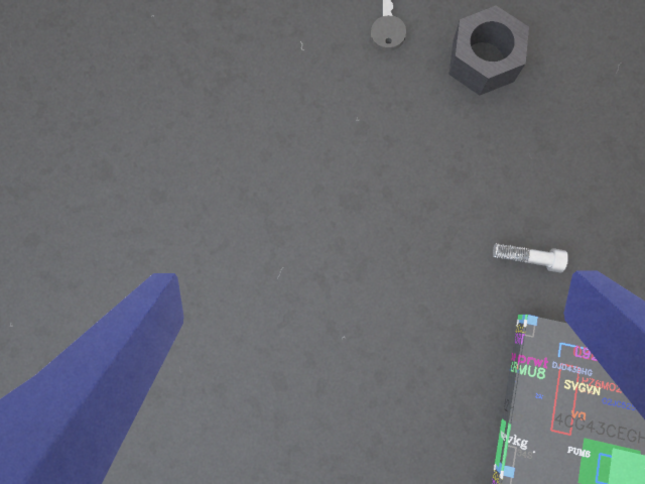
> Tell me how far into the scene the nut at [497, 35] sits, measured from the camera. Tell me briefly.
The z-distance from the camera to the nut at [497, 35] is 10.4in.
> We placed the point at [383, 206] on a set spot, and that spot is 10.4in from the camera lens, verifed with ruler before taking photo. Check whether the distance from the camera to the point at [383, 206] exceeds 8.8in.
yes
